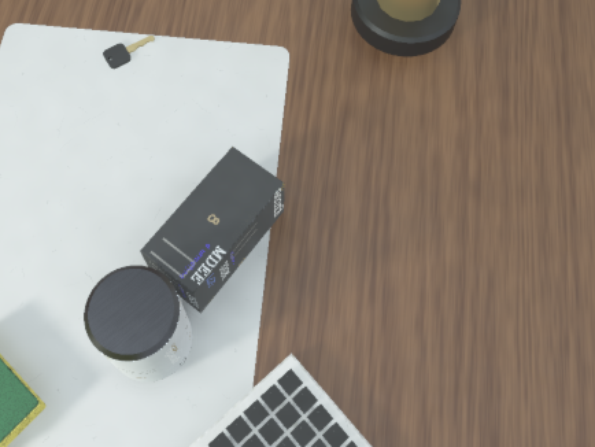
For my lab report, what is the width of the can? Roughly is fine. Around 3 in.
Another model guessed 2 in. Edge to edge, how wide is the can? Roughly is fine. Around 3 in.
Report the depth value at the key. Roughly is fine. Around 32 in.
